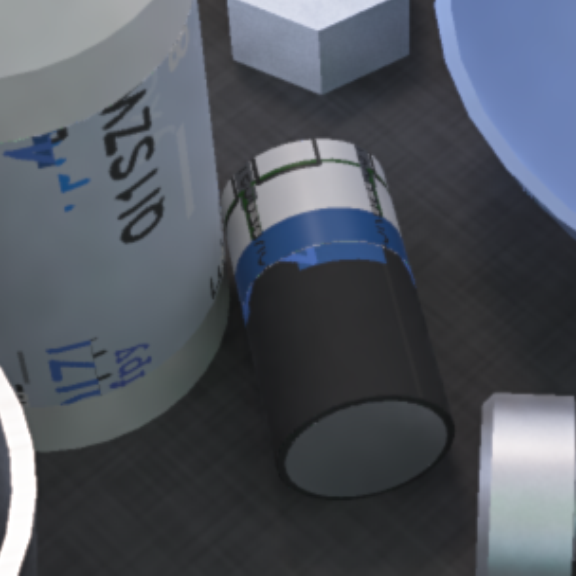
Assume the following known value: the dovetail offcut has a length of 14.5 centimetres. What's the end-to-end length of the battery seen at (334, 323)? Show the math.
Depth ≈ 42.2 cm
Edges: (290, 145), (377, 494)
Span in pixels = √((377 − 290)² + (494 − 145)²) = 360 px
Focal length ≈ 2250 px
True span = depth × span in pixels ÷ focal length = 42.2 × 360 ÷ 2250 = 6.8 cm
